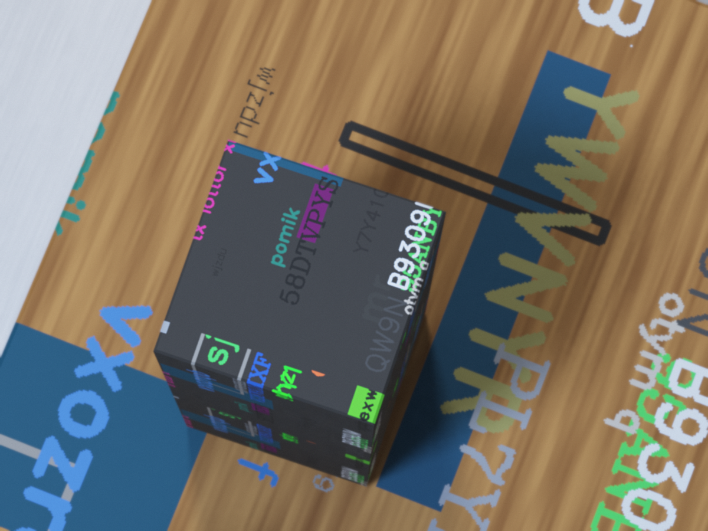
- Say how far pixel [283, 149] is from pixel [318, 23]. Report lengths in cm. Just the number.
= 5.2
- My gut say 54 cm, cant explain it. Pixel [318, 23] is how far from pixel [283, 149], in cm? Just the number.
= 5.2
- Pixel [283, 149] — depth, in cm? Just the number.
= 103.3
